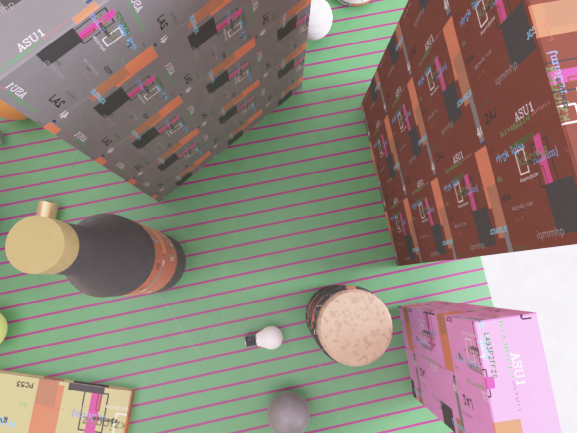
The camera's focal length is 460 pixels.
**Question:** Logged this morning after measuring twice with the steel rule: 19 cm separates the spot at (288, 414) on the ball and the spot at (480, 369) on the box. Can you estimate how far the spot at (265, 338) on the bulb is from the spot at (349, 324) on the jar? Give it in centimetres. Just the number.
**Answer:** 12.3

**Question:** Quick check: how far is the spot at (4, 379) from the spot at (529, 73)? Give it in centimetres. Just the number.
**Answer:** 48.7

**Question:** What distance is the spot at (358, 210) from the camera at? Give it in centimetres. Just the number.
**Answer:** 46.8

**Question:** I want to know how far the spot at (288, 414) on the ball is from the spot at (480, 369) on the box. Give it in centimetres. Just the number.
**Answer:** 19

